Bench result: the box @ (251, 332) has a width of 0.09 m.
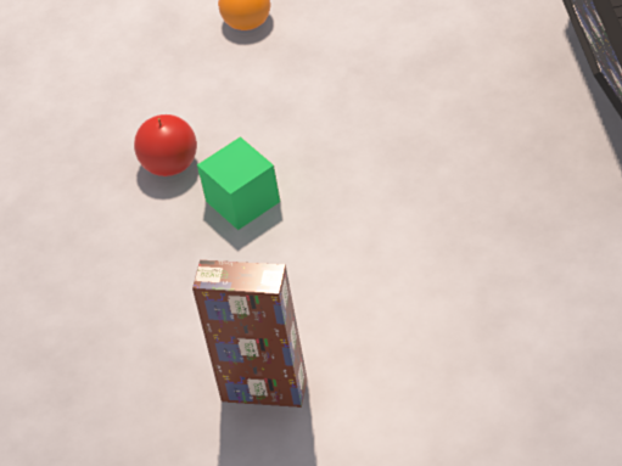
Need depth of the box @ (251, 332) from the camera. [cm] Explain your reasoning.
Real span ≈ 9.0 cm (your figure)
Edge pixels: (206, 341), (295, 324)
Apparent span = √((295 − 206)² + (341 − 324)²) = 91 px
Focal length ≈ 1870 px
Depth = focal length × real span ÷ apparent span = 1870 × 9.0 ÷ 91 = 184.9 cm
